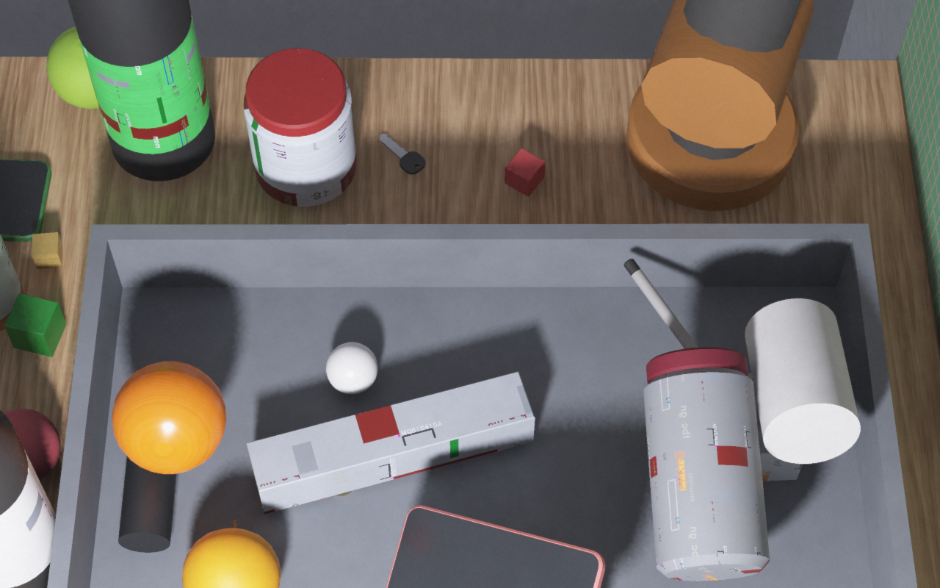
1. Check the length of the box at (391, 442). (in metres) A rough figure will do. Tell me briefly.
around 0.2 m
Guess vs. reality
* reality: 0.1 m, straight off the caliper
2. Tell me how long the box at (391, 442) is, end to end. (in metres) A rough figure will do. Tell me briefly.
0.1 m.
